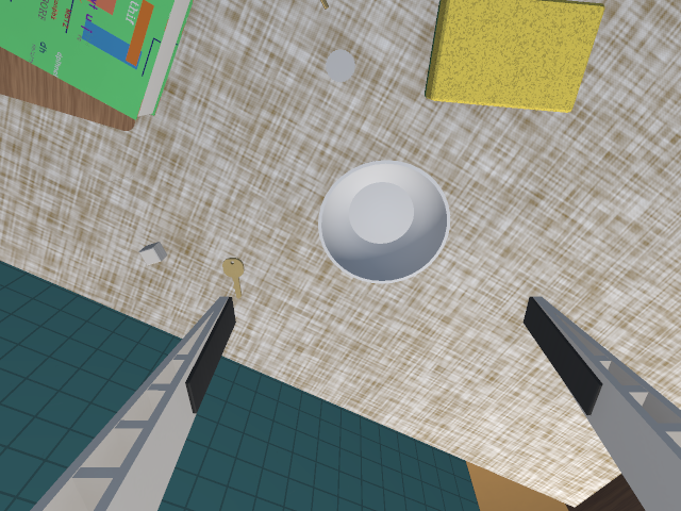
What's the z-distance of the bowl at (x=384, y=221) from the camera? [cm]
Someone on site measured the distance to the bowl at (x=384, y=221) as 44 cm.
44

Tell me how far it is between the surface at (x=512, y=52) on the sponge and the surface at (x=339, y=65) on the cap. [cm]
15

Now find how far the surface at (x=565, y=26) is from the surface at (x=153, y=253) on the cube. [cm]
46.8

